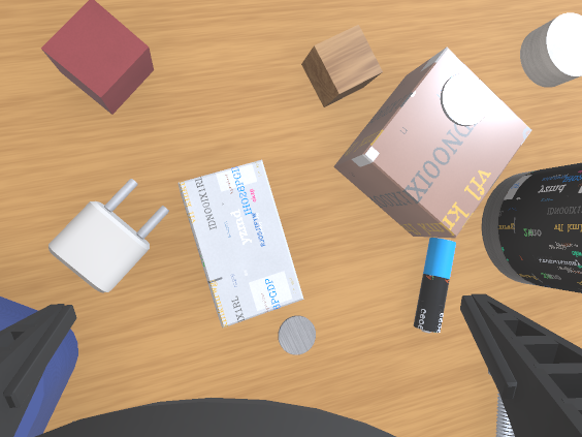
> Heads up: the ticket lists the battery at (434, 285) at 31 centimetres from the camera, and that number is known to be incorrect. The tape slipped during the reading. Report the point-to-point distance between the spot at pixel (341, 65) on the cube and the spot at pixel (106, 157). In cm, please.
12.3 centimetres.
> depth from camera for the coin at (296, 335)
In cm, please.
24.2 centimetres.
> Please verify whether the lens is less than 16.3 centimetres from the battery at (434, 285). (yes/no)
No.
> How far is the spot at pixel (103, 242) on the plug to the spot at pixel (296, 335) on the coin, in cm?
10.6 centimetres.
